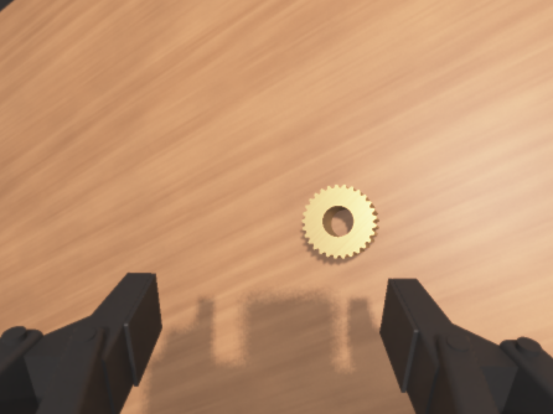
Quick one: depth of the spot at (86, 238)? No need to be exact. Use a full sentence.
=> The depth of the spot at (86, 238) is 10 inches.
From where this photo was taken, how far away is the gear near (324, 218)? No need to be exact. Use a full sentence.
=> The camera is separated from the gear near (324, 218) by 7 inches.
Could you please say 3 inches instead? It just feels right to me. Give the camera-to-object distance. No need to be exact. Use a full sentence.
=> Relative to the camera, the gear near (324, 218) sits at a depth of 7 inches.
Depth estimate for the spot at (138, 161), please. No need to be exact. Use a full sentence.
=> The camera depth at the spot at (138, 161) is 10 inches.
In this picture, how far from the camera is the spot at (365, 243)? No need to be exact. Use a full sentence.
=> The camera sees the spot at (365, 243) at a depth of 7 inches.
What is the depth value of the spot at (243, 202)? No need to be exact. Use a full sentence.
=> The spot at (243, 202) is at a depth of 9 inches.
